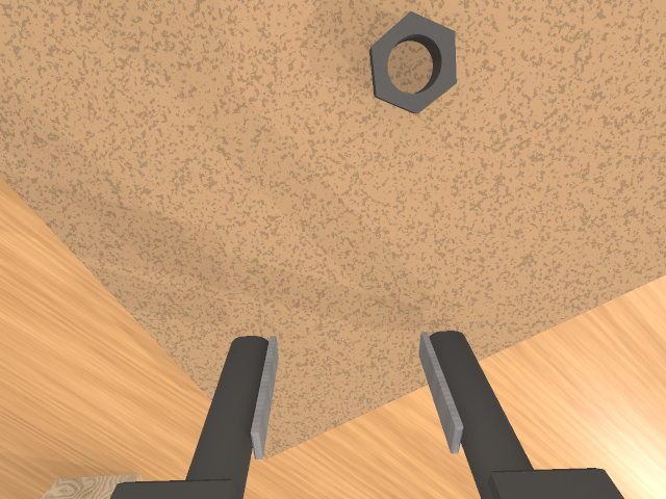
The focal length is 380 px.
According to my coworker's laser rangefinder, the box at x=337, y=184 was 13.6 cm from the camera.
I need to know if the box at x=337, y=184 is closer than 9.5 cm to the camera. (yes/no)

No.

